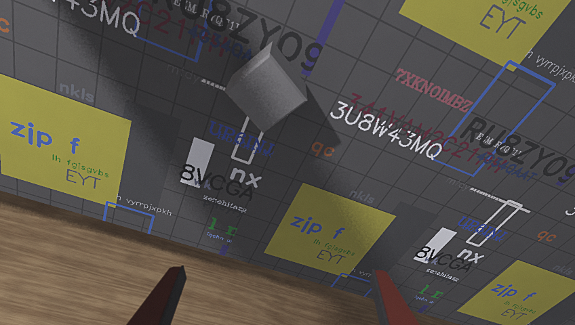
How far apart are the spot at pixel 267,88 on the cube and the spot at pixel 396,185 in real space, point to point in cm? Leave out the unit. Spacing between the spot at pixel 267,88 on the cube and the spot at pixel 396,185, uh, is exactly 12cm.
12

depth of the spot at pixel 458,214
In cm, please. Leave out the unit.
23.3

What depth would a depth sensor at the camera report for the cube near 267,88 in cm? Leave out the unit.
15.4

